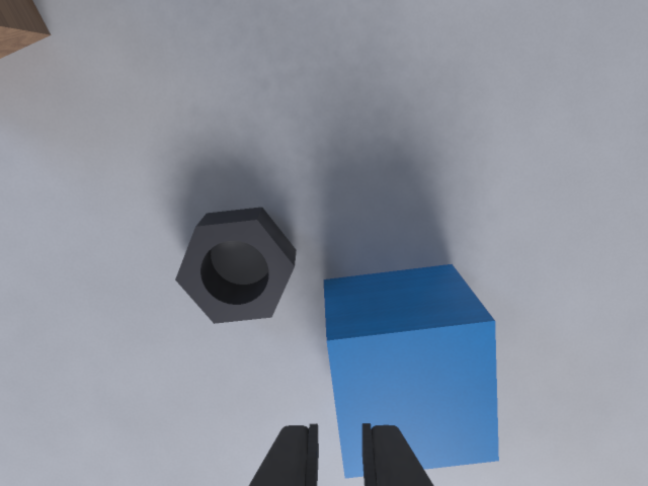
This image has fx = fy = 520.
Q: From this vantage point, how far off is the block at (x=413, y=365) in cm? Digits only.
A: 14
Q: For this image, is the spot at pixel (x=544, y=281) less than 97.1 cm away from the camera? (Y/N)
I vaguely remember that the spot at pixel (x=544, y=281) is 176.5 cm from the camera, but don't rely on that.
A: Y
